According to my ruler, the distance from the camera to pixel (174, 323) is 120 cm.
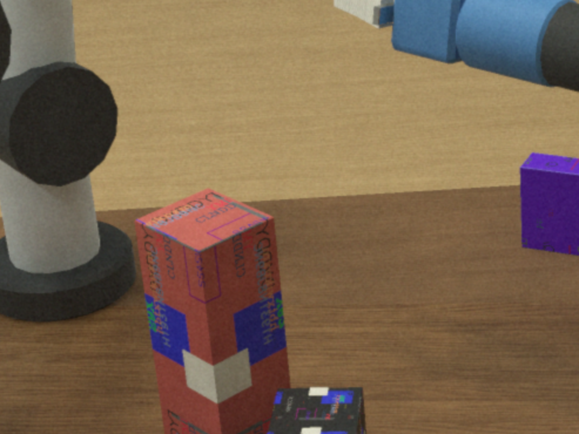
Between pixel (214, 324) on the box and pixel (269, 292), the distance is 5.1 cm.
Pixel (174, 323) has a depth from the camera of 120 cm.
